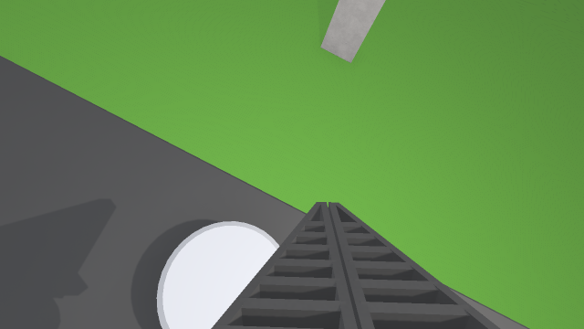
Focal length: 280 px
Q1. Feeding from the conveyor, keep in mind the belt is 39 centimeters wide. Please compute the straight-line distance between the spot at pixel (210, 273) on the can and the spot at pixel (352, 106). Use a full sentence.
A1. Measured point to point, the spot at pixel (210, 273) on the can and the spot at pixel (352, 106) are 139.9 centimeters apart.

